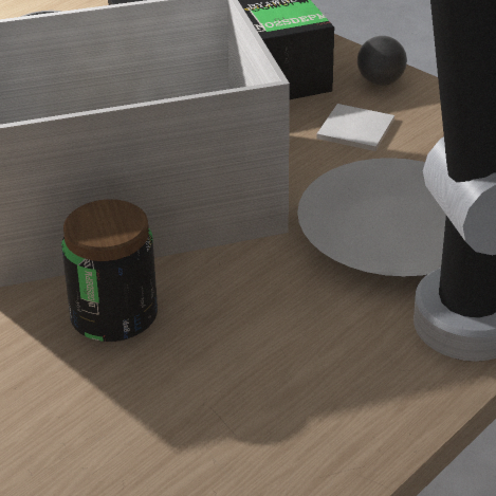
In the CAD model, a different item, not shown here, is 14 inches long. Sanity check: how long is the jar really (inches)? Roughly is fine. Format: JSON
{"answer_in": 5}
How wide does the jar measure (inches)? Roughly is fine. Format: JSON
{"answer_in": 3}
